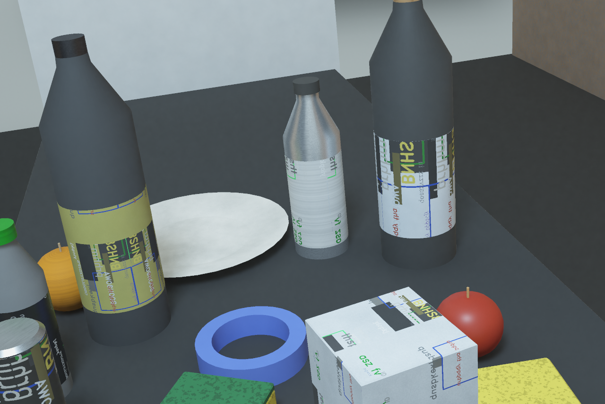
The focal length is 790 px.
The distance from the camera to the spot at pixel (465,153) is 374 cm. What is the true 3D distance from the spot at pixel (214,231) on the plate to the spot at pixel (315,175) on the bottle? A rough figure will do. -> about 20 cm
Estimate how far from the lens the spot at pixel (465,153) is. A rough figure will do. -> 374 cm
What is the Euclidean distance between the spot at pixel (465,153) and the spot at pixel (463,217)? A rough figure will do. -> about 280 cm
